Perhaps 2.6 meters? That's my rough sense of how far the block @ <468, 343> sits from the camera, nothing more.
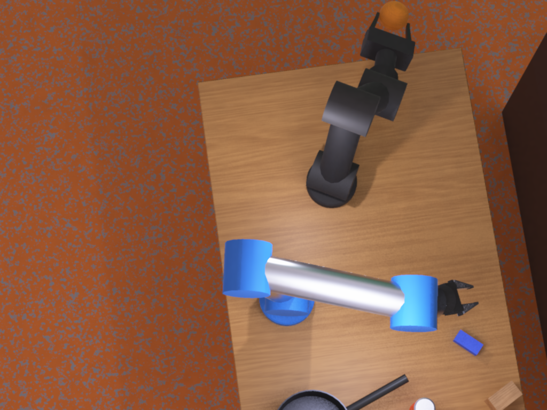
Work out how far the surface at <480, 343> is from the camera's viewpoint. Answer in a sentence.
The scene depth at the surface at <480, 343> is 3.55 meters.

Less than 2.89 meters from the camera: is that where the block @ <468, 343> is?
No.

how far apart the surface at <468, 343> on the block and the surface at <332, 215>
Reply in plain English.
Straight-line distance, the surface at <468, 343> on the block to the surface at <332, 215>: 0.48 meters.

